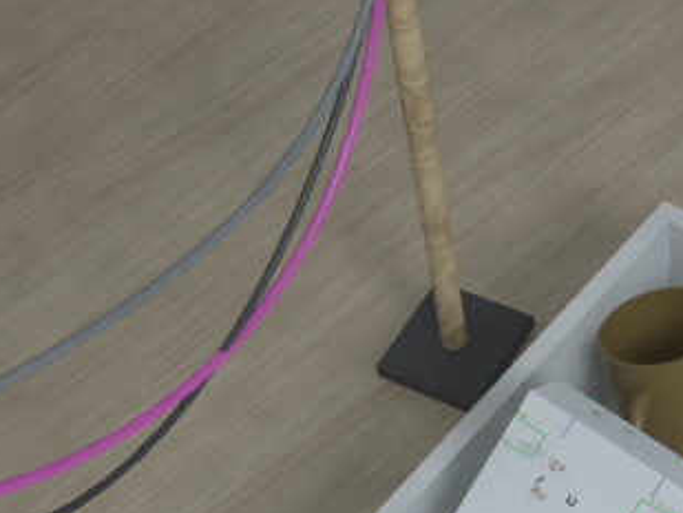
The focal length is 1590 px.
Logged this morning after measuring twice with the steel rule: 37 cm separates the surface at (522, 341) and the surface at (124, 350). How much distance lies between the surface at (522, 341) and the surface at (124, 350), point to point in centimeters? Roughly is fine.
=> 37
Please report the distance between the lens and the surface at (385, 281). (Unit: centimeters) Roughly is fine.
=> 149
